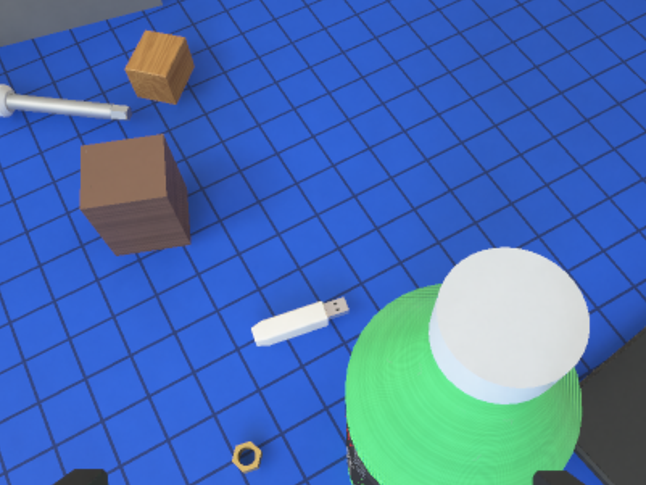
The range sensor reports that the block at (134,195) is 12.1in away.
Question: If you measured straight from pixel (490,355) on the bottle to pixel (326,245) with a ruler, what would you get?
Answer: 9.3in

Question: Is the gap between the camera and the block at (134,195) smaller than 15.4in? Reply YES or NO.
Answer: YES

